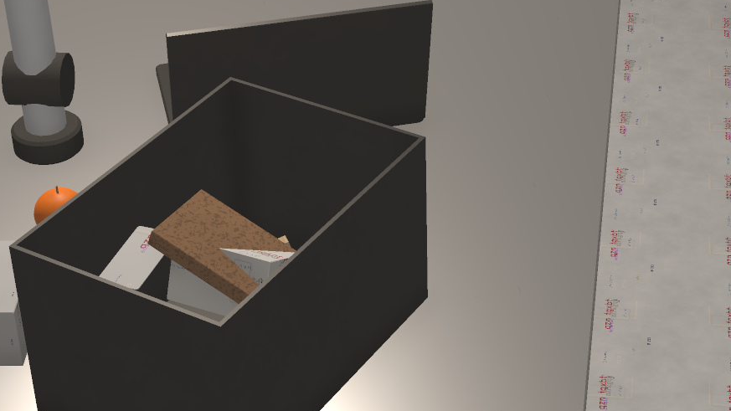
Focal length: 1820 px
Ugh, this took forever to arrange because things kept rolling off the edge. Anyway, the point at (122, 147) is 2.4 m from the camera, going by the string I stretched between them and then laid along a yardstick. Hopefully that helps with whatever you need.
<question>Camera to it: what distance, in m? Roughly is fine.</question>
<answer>2.4 m, as you mentioned.</answer>
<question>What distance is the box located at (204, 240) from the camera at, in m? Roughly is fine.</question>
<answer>The camera is 1.9 m from the box located at (204, 240).</answer>
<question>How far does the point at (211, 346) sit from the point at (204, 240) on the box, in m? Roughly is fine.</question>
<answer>Straight line: 0.2 m.</answer>
